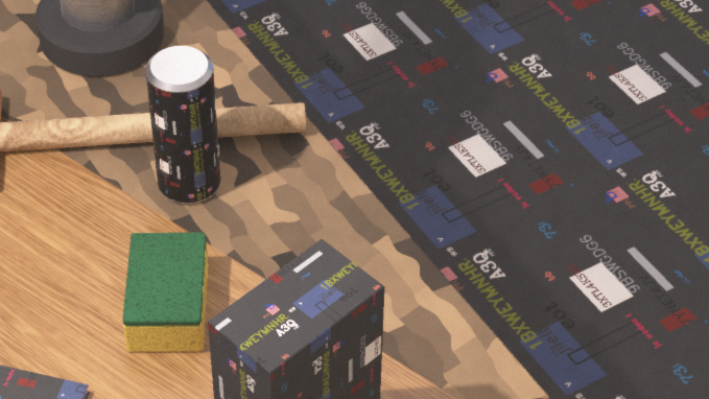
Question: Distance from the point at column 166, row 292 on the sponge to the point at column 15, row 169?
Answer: 22.4 centimetres

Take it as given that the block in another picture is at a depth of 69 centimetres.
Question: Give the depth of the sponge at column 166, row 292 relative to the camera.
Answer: 126.3 centimetres

